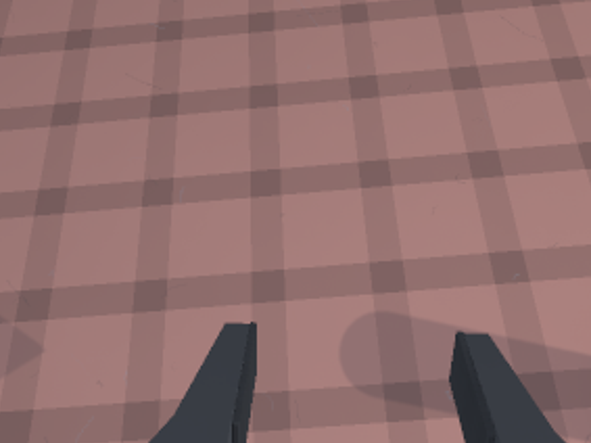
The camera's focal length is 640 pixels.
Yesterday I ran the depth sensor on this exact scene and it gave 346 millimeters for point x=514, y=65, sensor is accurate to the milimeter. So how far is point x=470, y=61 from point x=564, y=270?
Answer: around 129 millimeters
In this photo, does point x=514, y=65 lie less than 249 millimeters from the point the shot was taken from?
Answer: no
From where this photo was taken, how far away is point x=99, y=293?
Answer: around 309 millimeters
